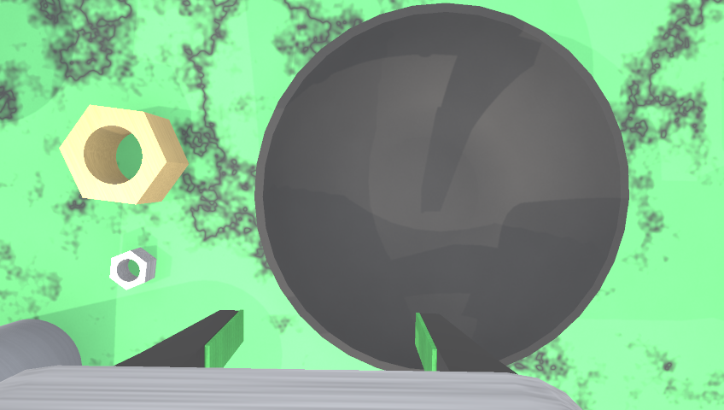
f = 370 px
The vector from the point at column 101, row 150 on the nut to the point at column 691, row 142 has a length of 27.1 cm.
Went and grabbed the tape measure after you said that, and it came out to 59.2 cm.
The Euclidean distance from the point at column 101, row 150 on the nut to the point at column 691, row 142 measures 59.2 cm.
